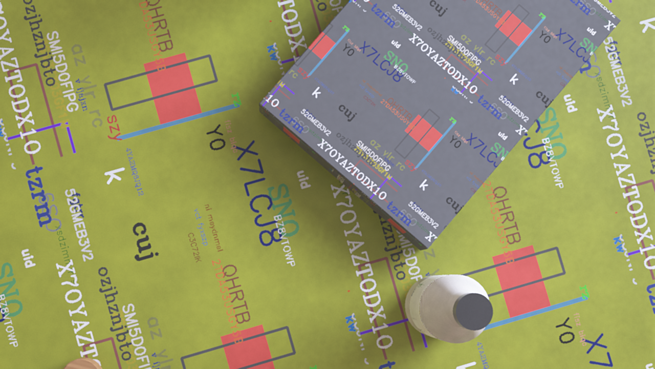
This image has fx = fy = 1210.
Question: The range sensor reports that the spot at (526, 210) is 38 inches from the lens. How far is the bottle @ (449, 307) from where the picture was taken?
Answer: About 31.5 inches

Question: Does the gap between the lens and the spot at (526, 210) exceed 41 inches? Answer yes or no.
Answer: No

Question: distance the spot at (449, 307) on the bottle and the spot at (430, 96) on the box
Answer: About 7.6 inches

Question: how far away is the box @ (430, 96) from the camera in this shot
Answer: About 36.3 inches

